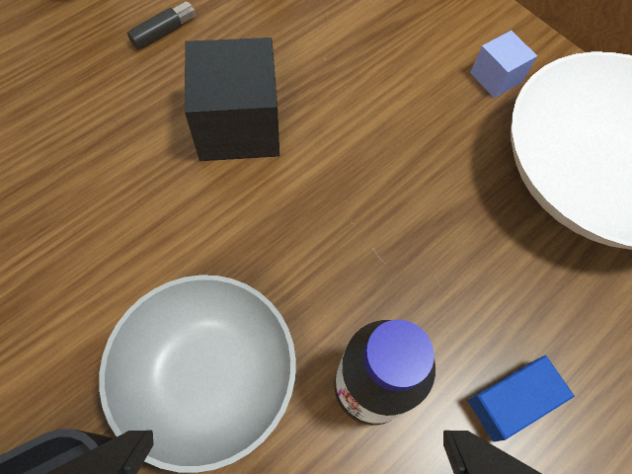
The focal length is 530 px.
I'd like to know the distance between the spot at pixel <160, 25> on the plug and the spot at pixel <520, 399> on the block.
approx. 37.1cm
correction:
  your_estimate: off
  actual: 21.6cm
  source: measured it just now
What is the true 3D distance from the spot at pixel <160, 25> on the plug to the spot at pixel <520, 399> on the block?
21.6cm
